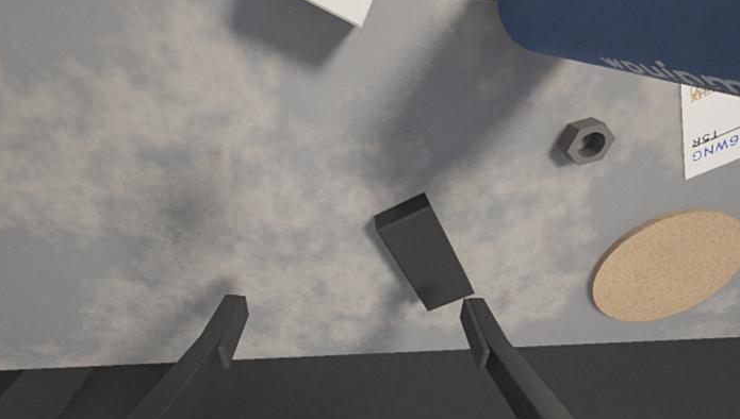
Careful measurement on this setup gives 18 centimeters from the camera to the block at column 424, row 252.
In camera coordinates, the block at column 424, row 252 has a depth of 18 centimeters.
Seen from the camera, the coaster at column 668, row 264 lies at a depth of 21 centimeters.
